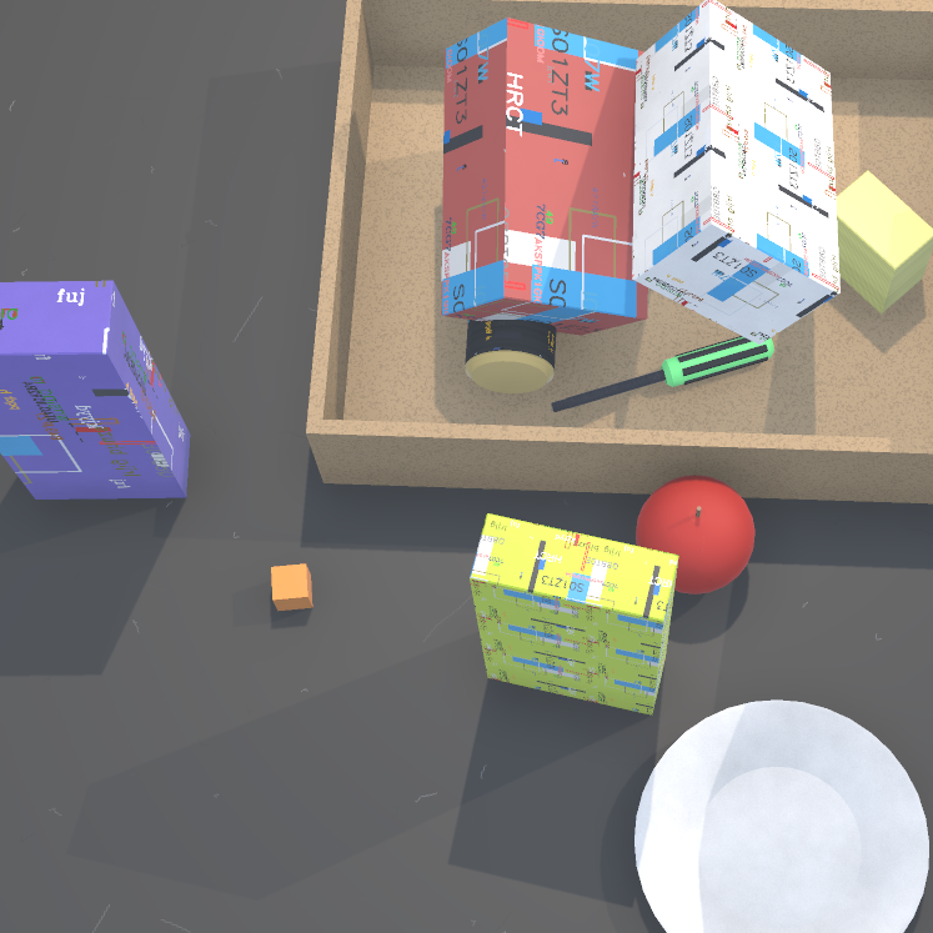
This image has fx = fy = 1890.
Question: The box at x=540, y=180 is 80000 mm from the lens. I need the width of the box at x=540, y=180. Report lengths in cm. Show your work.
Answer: 80000 mm can't be right, so I'll go by the picture.
Depth ≈ 109.0 cm
Edge pixels: (444, 175), (634, 177)
Apparent size = √((634 - 444)² + (177 - 175)²) = 190 px
Real size = depth · apparent size / focal length = 109.0 · 190 / 1890 = 11.0 cm
